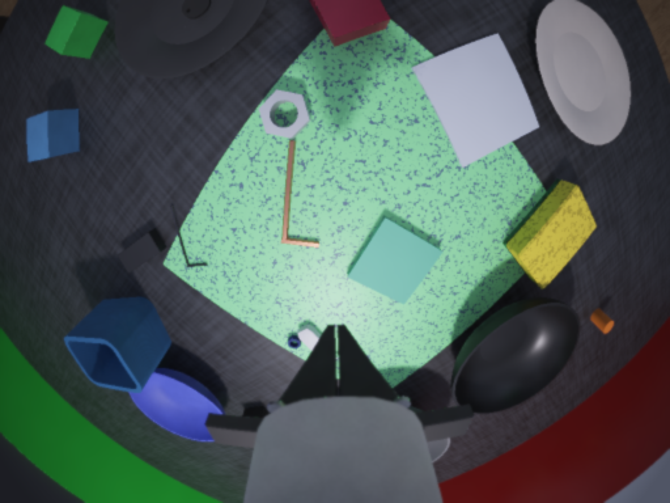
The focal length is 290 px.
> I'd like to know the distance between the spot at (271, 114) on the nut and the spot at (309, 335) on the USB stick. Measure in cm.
19.6cm
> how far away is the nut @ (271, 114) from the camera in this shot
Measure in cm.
18.8cm
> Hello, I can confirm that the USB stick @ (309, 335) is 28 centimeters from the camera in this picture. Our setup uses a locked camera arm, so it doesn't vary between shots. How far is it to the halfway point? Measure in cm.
14cm
